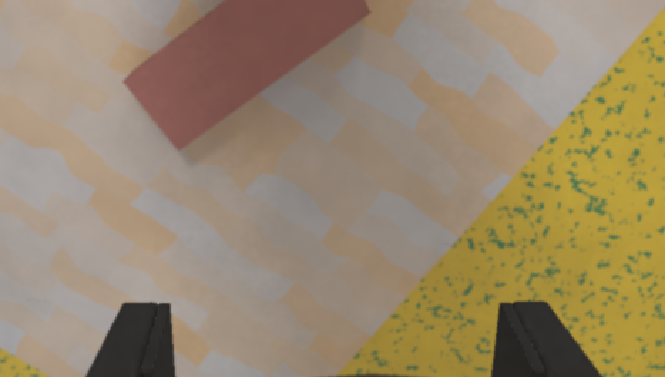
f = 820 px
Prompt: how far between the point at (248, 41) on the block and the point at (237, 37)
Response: about 5 millimeters

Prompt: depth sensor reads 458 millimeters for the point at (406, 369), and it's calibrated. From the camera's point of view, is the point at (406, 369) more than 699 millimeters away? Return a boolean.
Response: false

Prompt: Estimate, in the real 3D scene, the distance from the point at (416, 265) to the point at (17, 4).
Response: about 236 millimeters

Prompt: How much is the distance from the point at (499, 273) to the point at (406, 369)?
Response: about 74 millimeters

